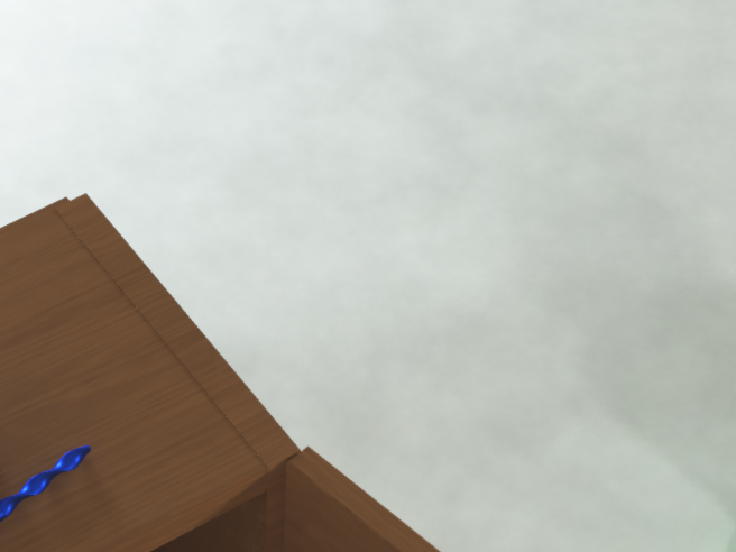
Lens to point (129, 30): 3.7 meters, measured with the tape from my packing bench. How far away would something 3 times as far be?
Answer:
11.1 meters
